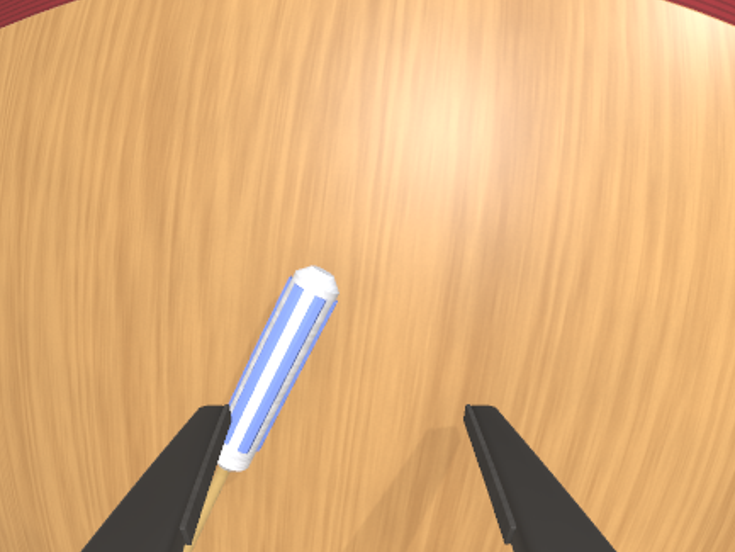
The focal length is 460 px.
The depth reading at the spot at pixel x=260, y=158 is 12.1 centimeters.
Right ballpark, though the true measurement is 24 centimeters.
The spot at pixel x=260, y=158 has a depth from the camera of 24 centimeters.
